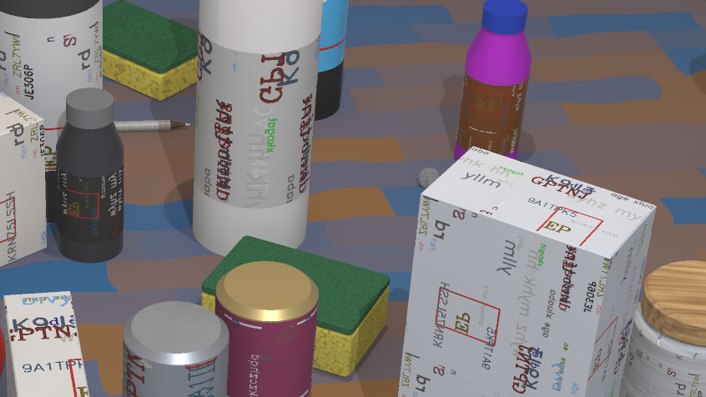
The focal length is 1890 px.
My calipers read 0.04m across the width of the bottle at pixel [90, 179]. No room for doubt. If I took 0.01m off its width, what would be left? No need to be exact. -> 0.03m
